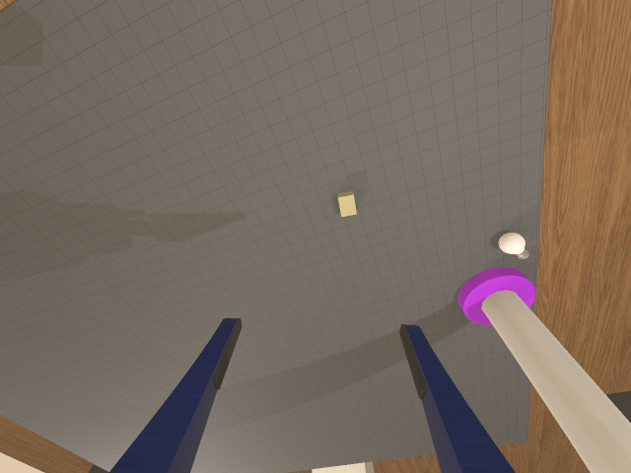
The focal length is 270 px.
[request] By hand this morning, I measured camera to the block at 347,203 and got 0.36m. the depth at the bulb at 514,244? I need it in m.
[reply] 0.371m
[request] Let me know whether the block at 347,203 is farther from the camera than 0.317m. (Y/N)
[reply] Y
